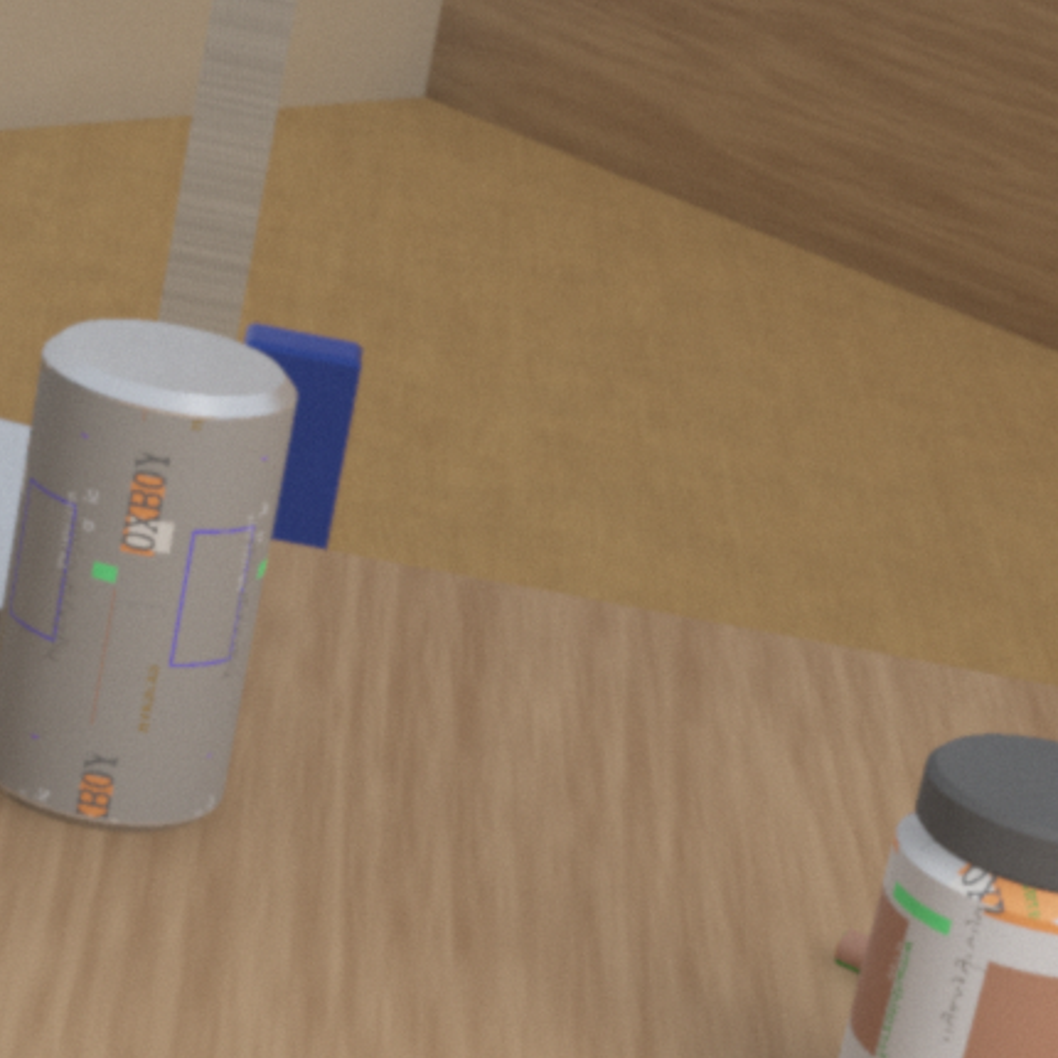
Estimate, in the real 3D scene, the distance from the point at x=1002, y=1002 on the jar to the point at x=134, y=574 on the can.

27.1 cm

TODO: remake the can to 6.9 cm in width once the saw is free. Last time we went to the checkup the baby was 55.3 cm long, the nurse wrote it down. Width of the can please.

6.5 cm

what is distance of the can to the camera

112.8 cm

